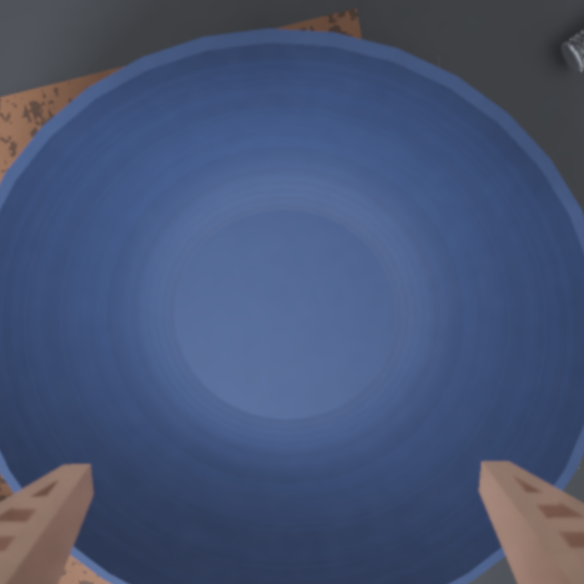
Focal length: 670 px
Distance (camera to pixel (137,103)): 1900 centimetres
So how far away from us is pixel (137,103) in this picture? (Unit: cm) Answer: It looks closer to 17.2 centimetres, so I'd double-check that 1900 centimetres.
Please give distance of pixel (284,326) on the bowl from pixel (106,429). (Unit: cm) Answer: 6.8 centimetres
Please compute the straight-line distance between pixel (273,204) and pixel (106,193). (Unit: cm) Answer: I'd say 5.2 centimetres.
